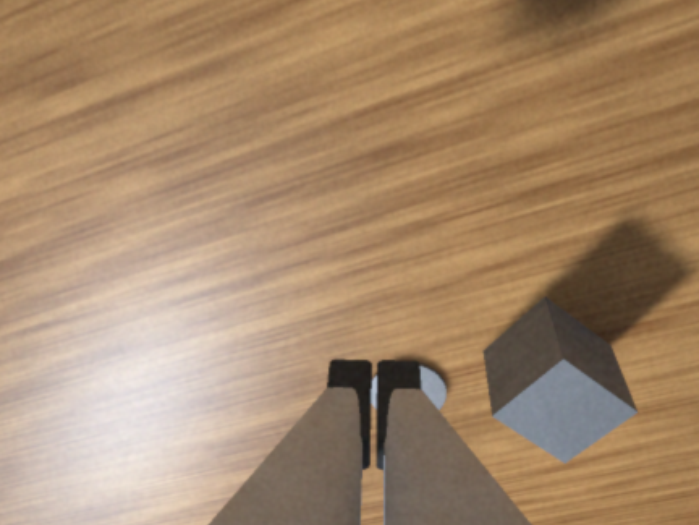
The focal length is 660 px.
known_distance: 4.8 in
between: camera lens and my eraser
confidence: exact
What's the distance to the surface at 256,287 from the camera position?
Depth: 8 in.
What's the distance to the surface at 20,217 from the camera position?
It's about 7 in away.
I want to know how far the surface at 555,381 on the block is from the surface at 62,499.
Roughly 8 in in a straight line.
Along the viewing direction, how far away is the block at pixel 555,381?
Estimated at 7 in.
